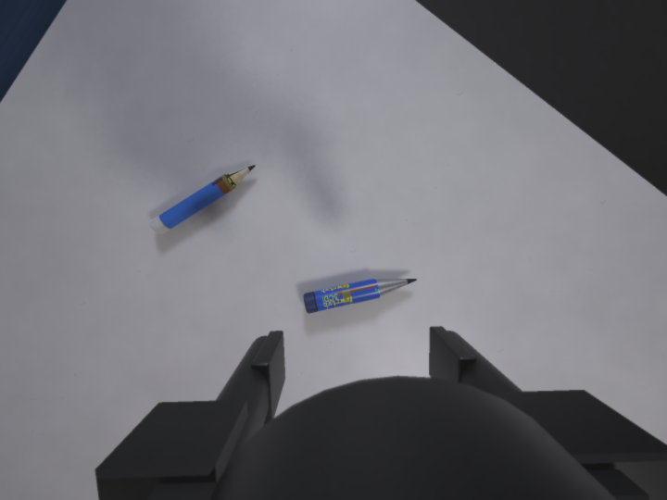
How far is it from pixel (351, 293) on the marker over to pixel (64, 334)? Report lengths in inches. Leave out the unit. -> 8.8
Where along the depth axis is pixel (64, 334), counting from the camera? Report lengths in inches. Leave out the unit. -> 8.2
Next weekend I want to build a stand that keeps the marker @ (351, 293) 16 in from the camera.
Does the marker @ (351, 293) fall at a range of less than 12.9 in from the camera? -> Yes.
